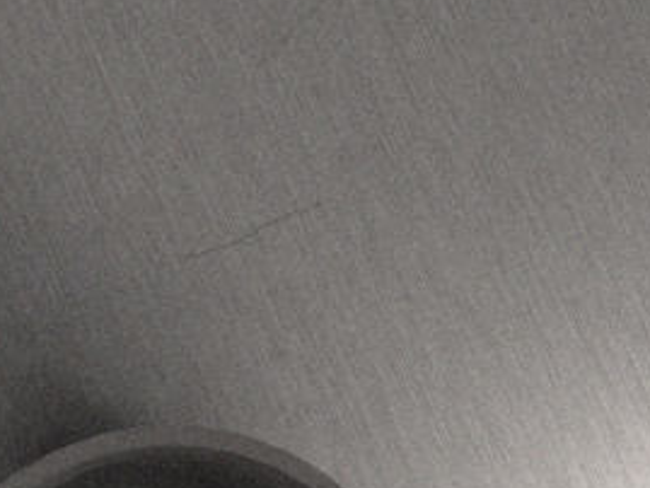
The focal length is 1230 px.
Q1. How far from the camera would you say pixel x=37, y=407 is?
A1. It's about 10.2 in away.

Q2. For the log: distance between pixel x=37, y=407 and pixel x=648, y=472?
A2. approx 5.5 in

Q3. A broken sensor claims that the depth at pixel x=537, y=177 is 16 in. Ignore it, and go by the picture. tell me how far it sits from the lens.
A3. 11.3 in, roughly.

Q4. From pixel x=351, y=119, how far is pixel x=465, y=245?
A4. Somewhere around 1.5 in.

